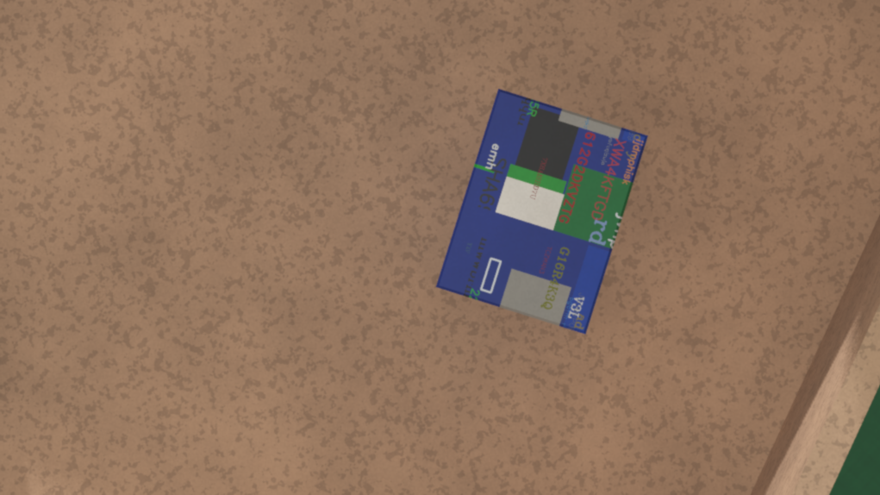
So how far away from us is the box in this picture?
1.3 metres

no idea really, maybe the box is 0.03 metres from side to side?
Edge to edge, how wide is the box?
0.05 metres

